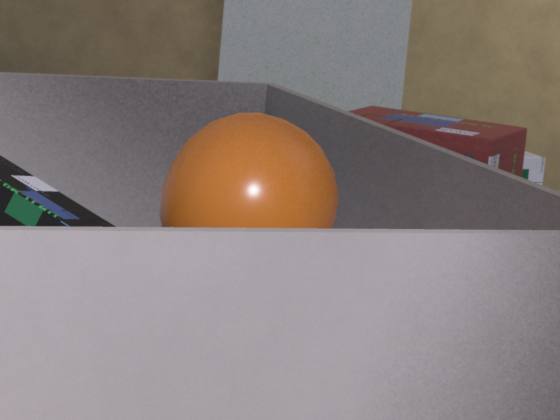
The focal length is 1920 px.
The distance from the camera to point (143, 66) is 388 cm.
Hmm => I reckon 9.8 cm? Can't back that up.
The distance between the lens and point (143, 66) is 388 cm.
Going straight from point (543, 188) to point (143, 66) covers 315.2 cm.
